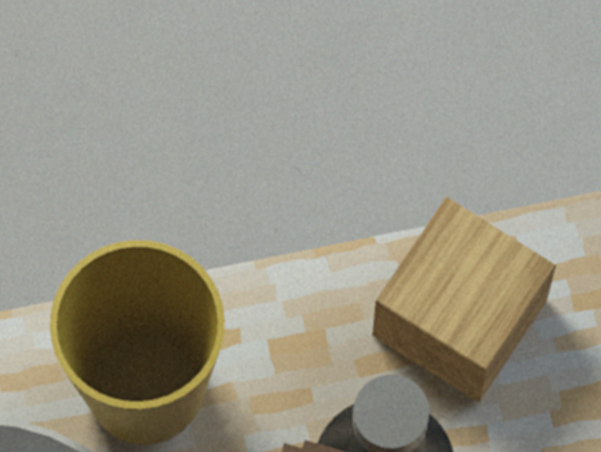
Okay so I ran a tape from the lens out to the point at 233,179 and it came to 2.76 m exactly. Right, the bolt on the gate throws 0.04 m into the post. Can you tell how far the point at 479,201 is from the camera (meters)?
2.76 m

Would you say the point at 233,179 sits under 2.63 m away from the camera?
no

